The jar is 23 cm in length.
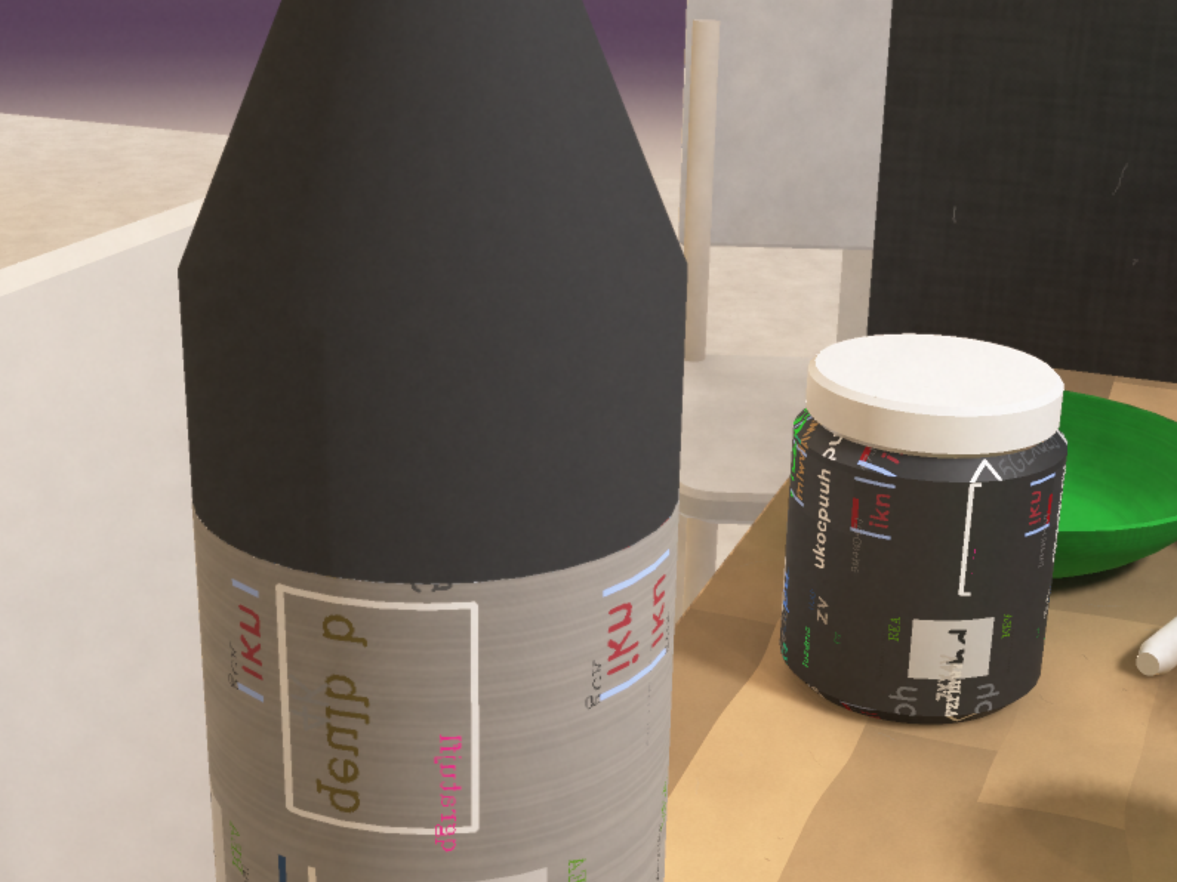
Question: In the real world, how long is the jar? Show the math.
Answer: Physical size = 23.0 cm (as stated)
No estimate is needed, so the answer is 23.0 cm.
